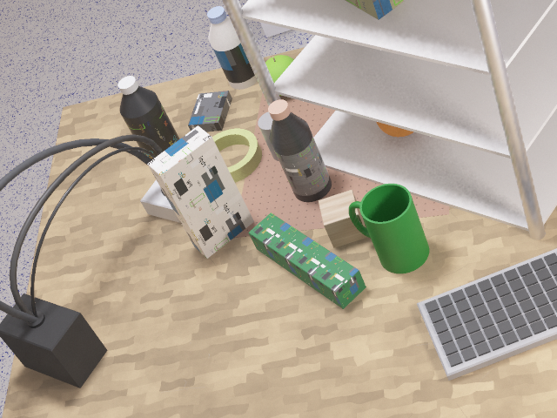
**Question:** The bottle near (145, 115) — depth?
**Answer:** 1.9 metres.

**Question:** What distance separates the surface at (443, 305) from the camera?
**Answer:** 1.58 metres.

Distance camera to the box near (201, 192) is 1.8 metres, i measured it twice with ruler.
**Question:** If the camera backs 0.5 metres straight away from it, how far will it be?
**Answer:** 2.3 metres.

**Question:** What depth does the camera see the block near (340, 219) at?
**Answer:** 1.76 metres.

